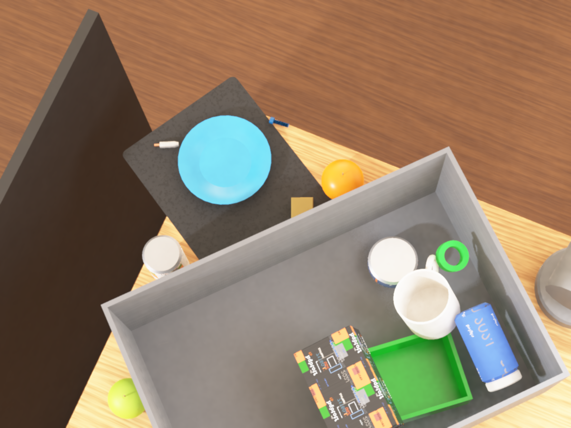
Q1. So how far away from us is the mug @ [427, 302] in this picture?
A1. About 6.3 feet from the camera.

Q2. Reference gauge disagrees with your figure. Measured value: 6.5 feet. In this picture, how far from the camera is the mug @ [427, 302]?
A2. No need to estimate: it's 6.5 feet.

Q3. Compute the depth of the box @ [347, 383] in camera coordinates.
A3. 6.2 feet.

